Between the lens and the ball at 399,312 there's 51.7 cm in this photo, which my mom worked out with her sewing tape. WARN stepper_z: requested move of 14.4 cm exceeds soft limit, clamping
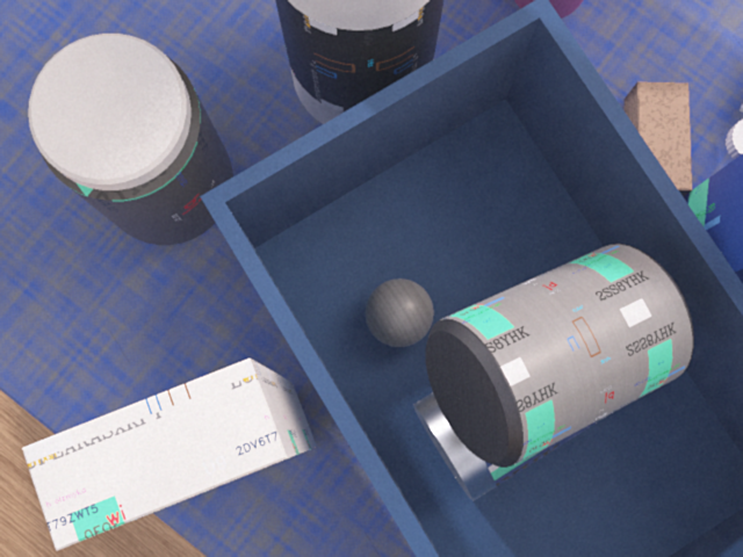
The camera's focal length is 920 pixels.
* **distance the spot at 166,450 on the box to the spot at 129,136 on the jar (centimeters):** 16.1
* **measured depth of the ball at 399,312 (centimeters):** 51.7
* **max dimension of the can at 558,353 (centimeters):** 12.6
